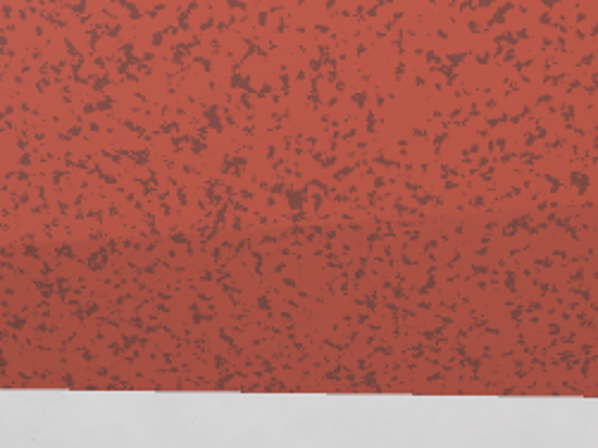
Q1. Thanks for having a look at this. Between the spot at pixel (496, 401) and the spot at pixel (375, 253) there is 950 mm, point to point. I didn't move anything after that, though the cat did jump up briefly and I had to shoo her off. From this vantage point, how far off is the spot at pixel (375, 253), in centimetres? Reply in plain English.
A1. The camera is separated from the spot at pixel (375, 253) by 28.2 cm.

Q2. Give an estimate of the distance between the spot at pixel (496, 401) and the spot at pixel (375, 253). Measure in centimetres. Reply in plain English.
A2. A string stretched from the spot at pixel (496, 401) to the spot at pixel (375, 253) would measure 95 cm.

